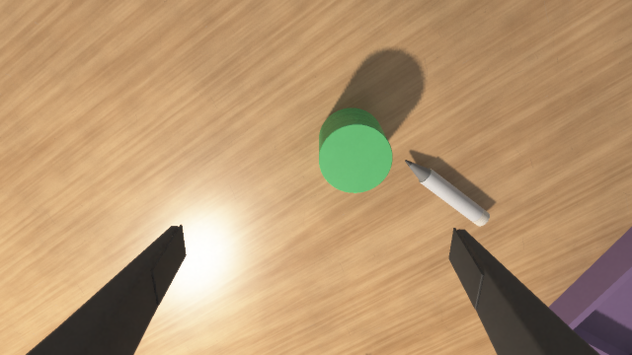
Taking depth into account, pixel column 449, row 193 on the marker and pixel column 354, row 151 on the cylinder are 99 millimeters apart.
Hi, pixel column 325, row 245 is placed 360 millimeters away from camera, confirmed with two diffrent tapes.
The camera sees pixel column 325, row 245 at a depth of 360 millimeters.
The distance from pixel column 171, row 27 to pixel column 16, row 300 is 307 millimeters.
